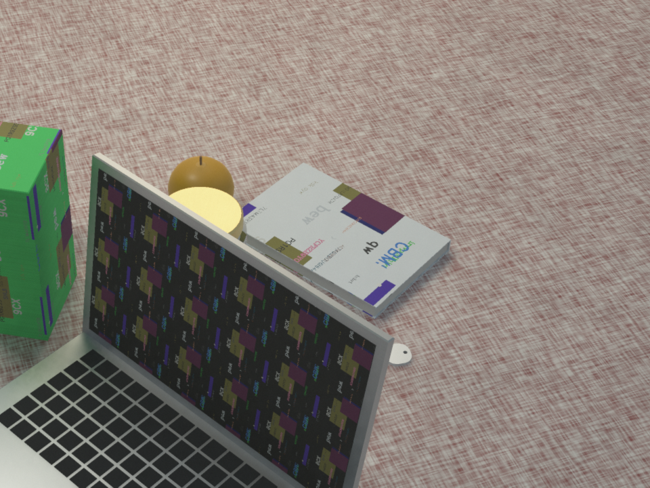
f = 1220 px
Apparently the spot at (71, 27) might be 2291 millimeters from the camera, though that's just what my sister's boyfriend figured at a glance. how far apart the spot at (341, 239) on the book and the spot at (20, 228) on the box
340 millimeters

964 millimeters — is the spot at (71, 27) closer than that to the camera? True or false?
false

